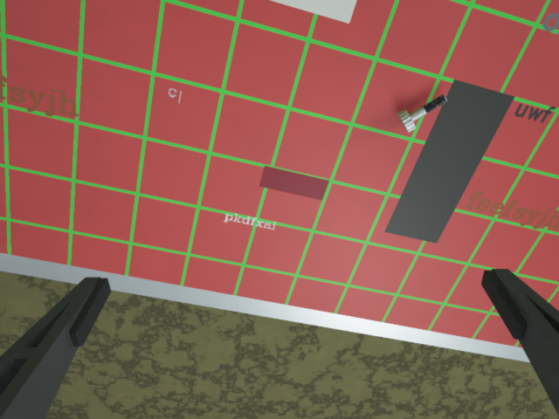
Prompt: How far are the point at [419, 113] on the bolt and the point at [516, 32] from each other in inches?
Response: roughly 2.3 in

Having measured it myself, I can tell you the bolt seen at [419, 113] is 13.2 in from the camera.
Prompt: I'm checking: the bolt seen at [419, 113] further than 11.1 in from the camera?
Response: yes

